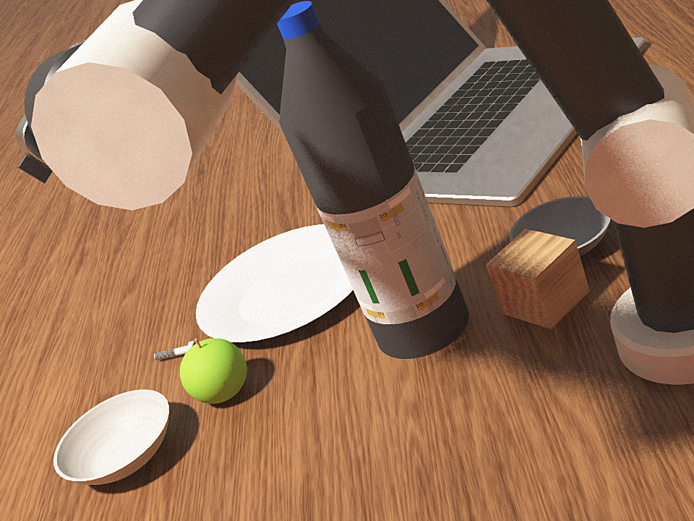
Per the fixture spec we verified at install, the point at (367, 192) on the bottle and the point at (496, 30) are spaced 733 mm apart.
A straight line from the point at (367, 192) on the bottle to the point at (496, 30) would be 733 mm long.
